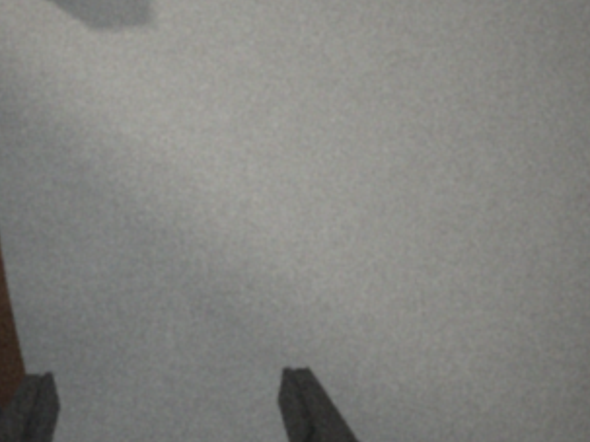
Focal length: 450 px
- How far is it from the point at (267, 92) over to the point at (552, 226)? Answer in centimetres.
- approx. 18 cm
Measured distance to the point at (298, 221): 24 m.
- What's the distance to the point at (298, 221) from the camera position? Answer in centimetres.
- 24 m can't be right. It looks like about 24.5 cm.
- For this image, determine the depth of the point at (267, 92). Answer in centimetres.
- approx. 22.2 cm
